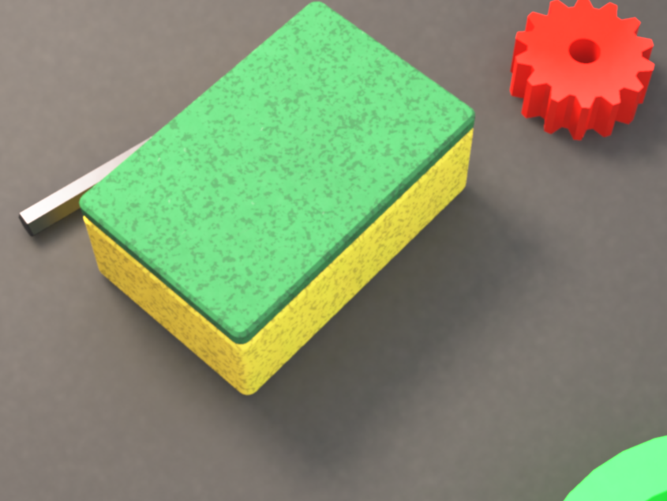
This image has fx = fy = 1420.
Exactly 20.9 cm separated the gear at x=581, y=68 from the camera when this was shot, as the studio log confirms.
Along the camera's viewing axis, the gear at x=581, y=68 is 20.9 cm out.
